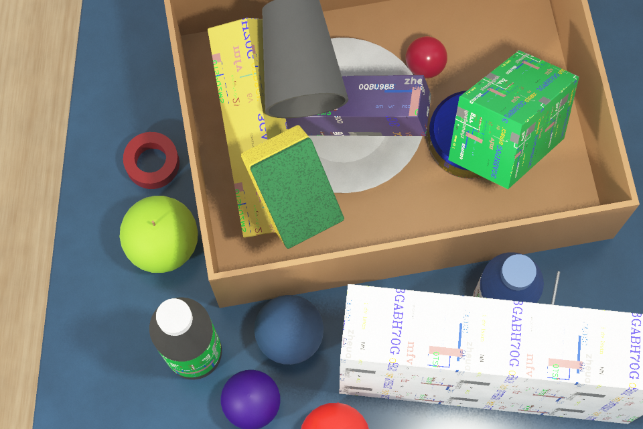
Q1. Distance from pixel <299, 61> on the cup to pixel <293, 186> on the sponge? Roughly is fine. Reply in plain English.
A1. I'd say 12 cm.

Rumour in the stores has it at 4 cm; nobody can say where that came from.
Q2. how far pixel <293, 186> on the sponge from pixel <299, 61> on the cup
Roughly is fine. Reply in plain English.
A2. That's roughly 12 cm.

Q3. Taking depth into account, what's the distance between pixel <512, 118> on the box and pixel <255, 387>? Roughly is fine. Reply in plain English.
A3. The distance is about 34 cm.

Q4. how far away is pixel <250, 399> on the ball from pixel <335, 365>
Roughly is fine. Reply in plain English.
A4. Approximately 11 cm.

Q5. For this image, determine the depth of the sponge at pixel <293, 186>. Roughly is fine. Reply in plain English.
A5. Looks like 120 cm.

